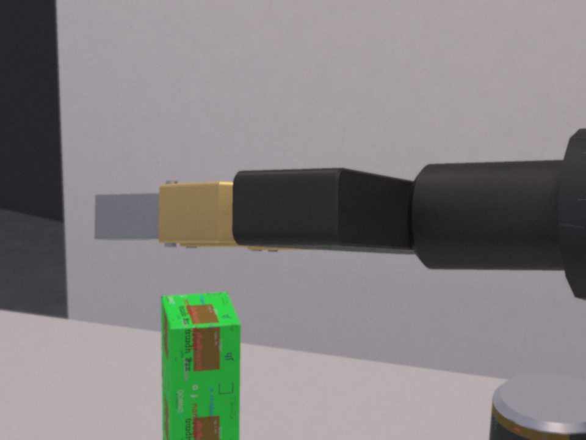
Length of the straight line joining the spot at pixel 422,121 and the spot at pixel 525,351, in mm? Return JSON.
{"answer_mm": 242}
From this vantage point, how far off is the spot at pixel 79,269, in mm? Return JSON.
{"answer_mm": 1330}
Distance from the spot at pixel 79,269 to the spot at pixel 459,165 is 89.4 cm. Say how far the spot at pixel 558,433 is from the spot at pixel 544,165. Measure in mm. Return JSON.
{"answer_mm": 337}
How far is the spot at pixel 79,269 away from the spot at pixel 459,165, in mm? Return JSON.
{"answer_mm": 894}
